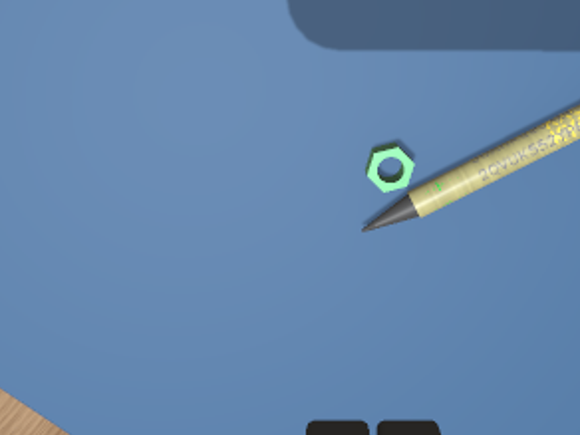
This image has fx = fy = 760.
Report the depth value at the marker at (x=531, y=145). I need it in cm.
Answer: 28.4
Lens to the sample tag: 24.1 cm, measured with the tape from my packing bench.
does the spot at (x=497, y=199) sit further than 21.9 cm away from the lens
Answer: yes
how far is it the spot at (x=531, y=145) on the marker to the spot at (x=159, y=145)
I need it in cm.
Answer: 14.1
